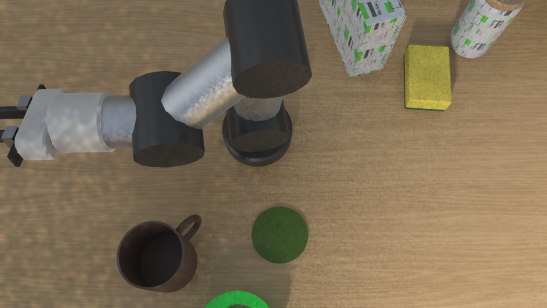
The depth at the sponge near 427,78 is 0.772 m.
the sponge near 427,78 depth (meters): 0.772
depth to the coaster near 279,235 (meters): 0.722
